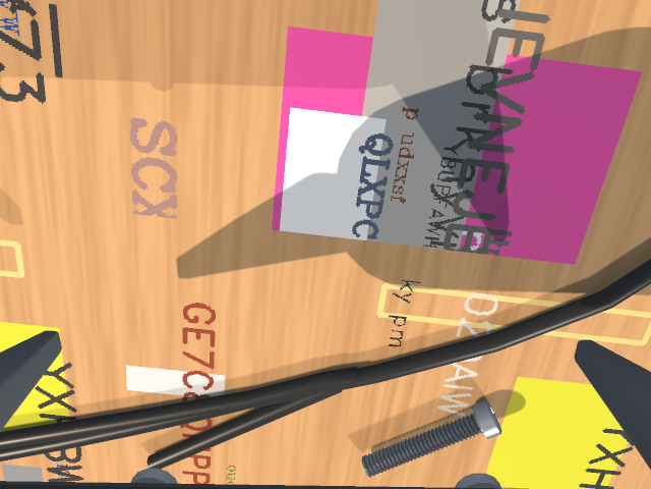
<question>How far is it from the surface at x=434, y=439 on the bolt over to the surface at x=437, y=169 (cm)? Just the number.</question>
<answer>7.4</answer>
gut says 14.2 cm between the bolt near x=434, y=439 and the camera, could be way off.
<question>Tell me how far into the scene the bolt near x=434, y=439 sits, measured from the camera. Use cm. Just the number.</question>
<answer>13.5</answer>
